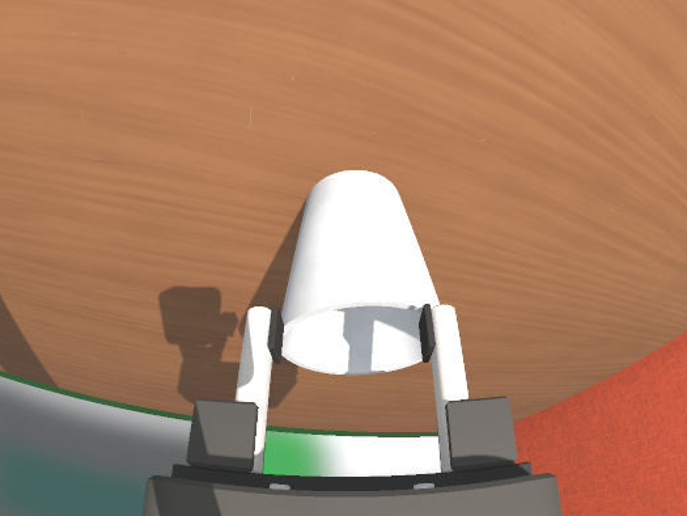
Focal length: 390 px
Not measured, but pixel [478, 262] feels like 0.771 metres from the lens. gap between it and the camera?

approximately 0.26 metres

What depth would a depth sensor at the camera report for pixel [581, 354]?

approximately 0.43 metres

